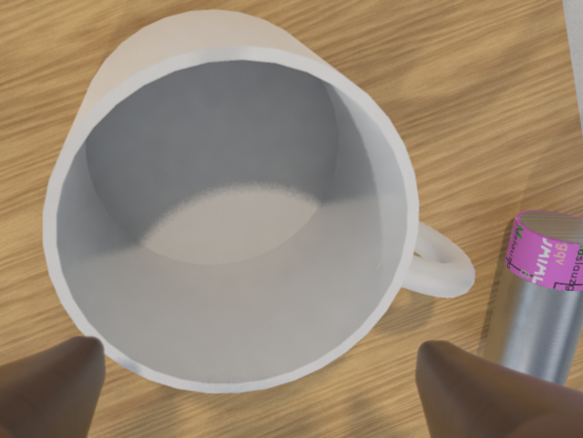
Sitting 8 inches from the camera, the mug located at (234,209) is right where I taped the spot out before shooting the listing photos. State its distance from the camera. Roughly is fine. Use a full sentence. The mug located at (234,209) is at a depth of 8 inches.
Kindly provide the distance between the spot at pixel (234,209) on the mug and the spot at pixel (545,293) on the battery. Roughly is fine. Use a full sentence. The segment joining the spot at pixel (234,209) on the mug and the spot at pixel (545,293) on the battery has a length of 4 inches.
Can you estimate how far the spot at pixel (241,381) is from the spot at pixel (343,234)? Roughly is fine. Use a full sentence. The 3D distance between the spot at pixel (343,234) and the spot at pixel (241,381) comes to 2 inches.
